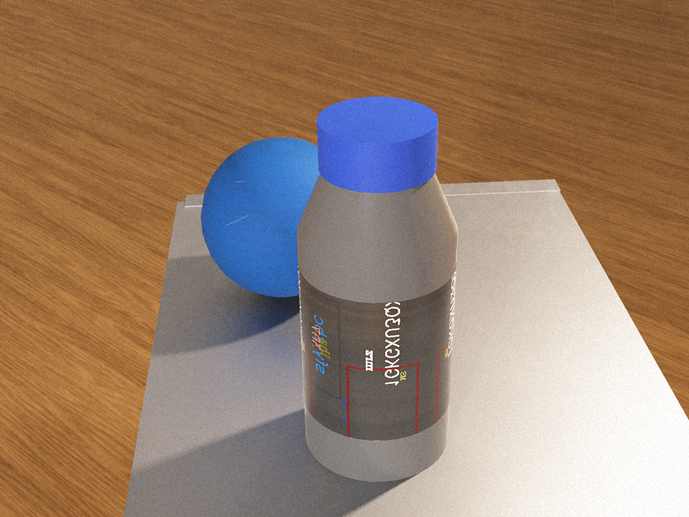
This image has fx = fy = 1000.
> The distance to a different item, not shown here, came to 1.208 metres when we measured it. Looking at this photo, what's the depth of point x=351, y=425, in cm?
about 27.3 cm
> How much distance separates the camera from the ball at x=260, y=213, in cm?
about 33 cm
